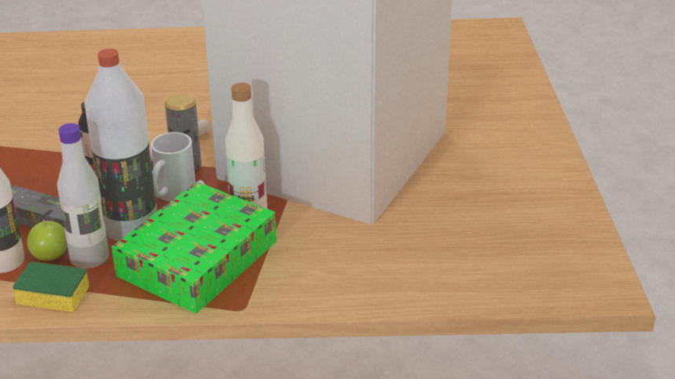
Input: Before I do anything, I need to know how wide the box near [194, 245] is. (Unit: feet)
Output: about 0.7 feet
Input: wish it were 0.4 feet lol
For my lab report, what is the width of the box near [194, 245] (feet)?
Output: about 0.7 feet
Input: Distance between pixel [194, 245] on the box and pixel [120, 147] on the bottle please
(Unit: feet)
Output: about 0.6 feet
